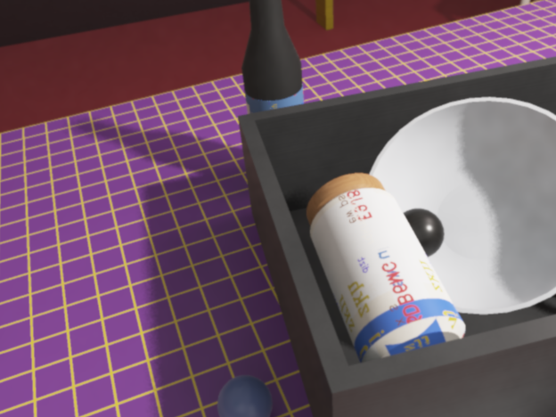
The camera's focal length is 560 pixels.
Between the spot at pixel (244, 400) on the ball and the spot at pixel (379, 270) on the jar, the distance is 13.8cm.
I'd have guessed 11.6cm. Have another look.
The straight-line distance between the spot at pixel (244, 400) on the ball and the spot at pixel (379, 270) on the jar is 13.8cm.
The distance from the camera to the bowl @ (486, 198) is 45.2cm.
